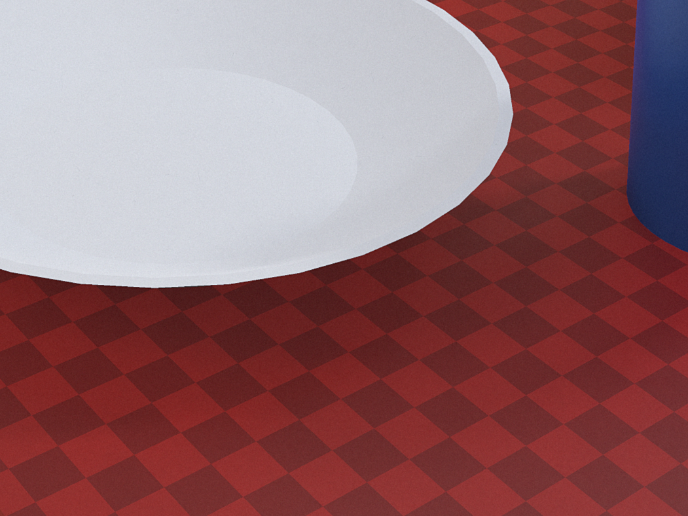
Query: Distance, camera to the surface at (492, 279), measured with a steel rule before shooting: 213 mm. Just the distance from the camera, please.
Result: 213 mm.
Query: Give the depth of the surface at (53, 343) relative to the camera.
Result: 195 mm.
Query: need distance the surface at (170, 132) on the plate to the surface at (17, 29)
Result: 39 mm.
